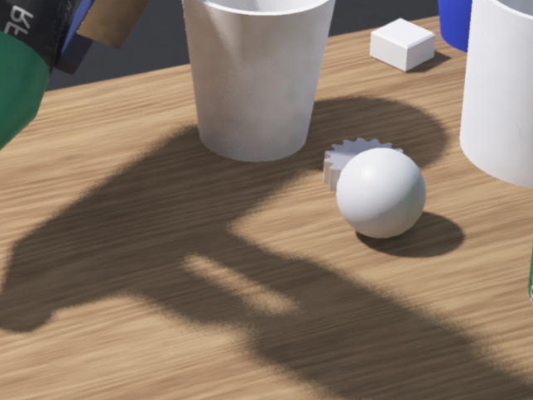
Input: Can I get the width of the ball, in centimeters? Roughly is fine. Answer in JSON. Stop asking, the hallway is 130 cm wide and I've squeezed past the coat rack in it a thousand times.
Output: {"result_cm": 4}
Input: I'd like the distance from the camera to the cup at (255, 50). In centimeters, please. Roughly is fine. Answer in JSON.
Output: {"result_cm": 105}
